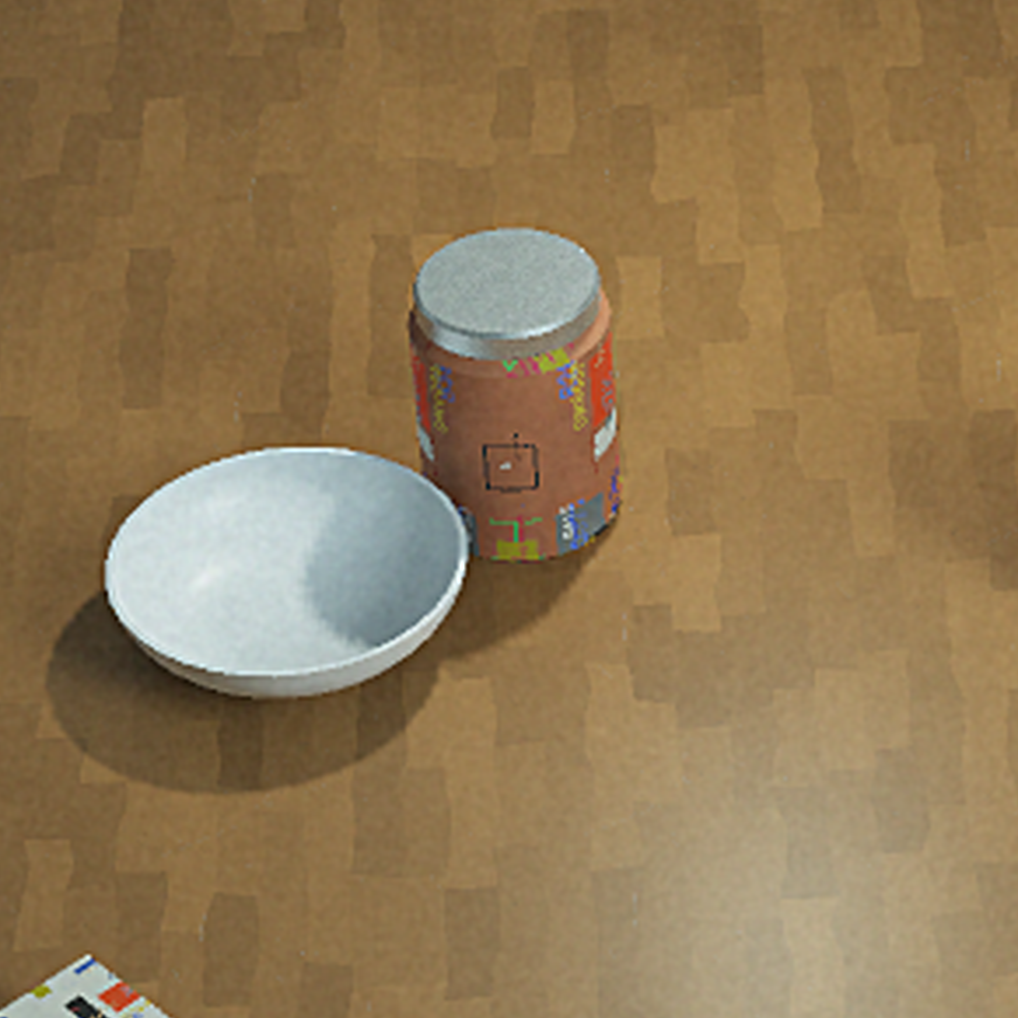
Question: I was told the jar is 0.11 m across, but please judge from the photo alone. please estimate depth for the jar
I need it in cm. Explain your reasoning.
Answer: Real span ≈ 8.6 cm
Edges: (417, 401), (613, 389)
Span in pixels = √((613 - 417)² + (401 - 389)²) = 196 px
Focal length ≈ 4840 px
Distance from the camera = focal length × real span / span in pixels = 4840 × 8.6 / 196 = 212.4 cm
